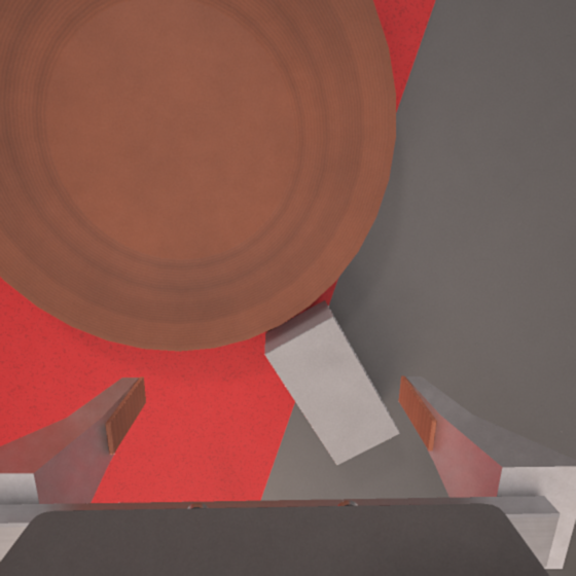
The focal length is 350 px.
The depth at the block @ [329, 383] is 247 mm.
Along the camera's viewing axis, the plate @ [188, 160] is 237 mm out.
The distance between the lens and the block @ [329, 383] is 247 mm.
